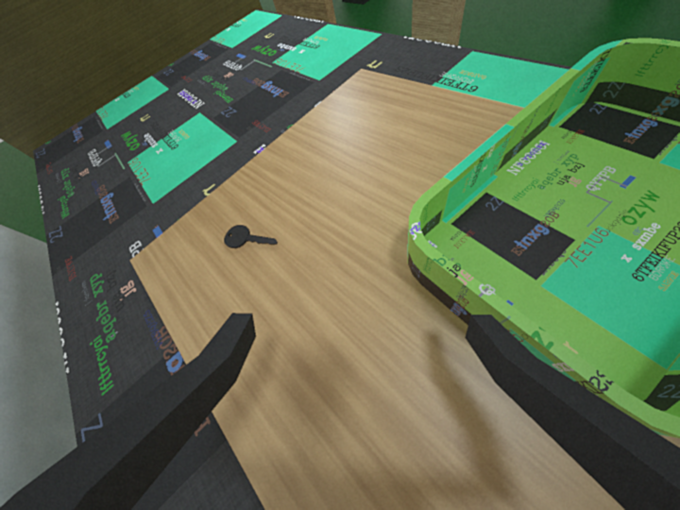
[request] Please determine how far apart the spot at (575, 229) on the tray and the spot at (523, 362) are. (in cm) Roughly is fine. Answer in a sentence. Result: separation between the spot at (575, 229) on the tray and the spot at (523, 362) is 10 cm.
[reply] A string stretched from the spot at (575, 229) on the tray to the spot at (523, 362) would measure 10 cm.
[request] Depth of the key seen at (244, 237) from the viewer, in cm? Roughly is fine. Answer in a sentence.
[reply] Along the camera's viewing axis, the key seen at (244, 237) is 16 cm out.
